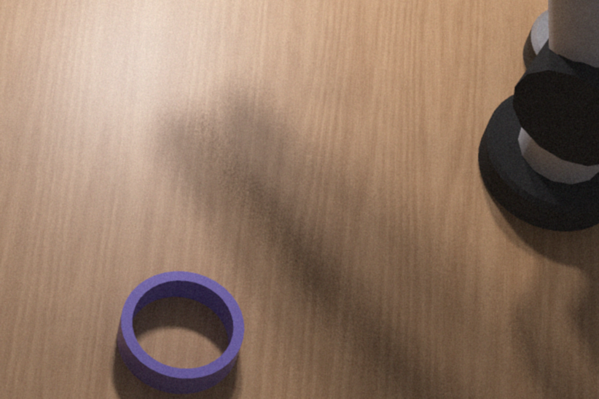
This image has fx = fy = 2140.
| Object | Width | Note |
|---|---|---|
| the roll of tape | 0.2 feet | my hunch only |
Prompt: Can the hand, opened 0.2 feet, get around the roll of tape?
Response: No

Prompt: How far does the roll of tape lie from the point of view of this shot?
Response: 5.3 feet

